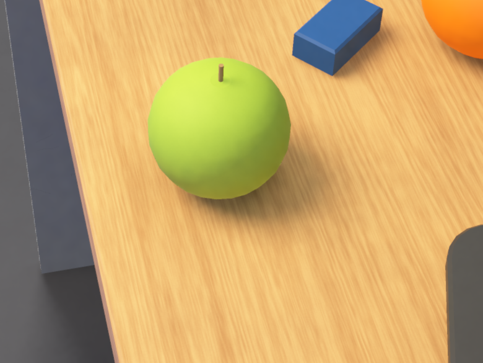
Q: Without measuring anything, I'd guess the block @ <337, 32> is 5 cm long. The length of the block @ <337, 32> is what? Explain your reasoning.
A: Depth ≈ 72.0 cm
Opposite edges: (305, 62), (368, 1)
Size in the image = √((368 - 305)² + (62 - 1)²) = 88 px
Focal length ≈ 1230 px
Real size = depth · size in the image / focal length = 72.0 · 88 / 1230 = 5.2 cm
